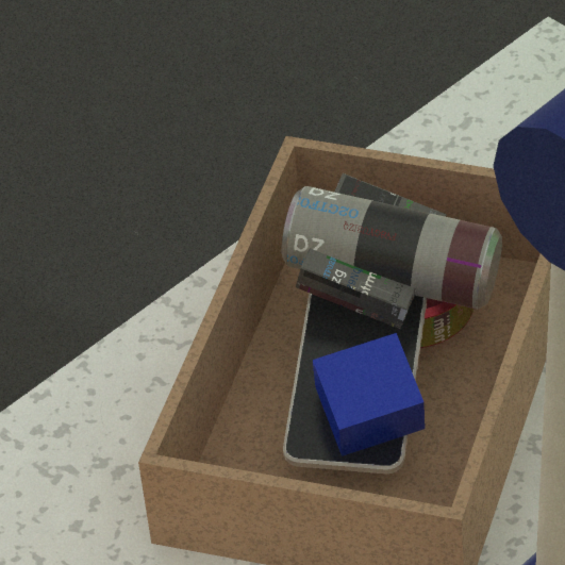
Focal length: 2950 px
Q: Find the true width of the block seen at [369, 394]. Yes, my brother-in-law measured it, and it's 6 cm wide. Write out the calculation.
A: Physical span = 6.0 cm (from the question)
No estimate is needed, so the answer is 6.0 cm.
